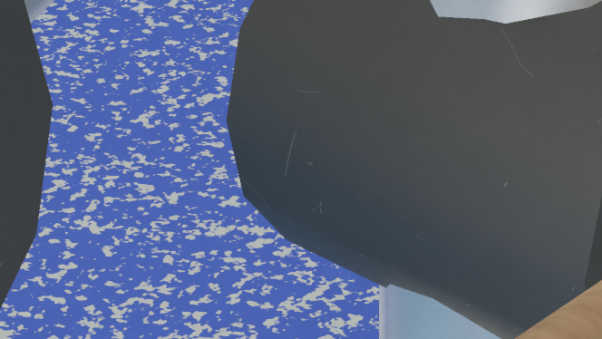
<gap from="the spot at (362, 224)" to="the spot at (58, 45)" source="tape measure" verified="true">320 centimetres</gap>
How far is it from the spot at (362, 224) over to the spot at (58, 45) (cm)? 320 centimetres
